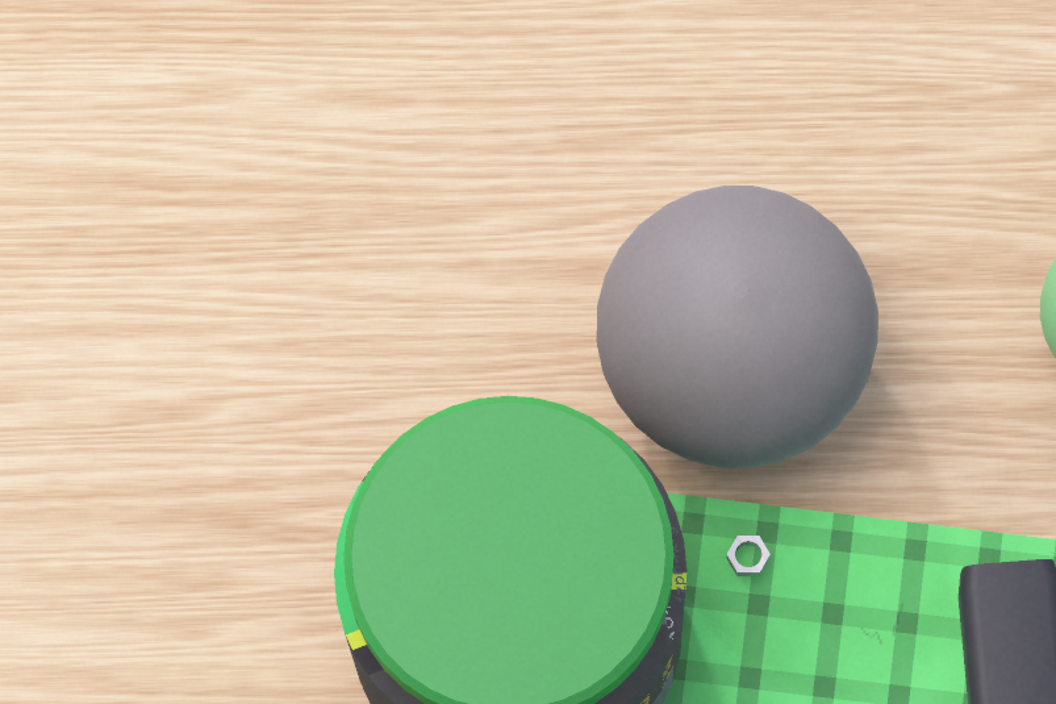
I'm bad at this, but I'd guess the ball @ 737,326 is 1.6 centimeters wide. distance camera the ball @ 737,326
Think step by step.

Physical span ≈ 6.9 cm
Endpoints: (597, 326), (877, 326)
Span in pixels = 877 - 597 = 280 px
Focal length ≈ 4450 px
Depth = focal length · physical span / span in pixels = 4450 · 6.9 / 280 = 109.7 cm
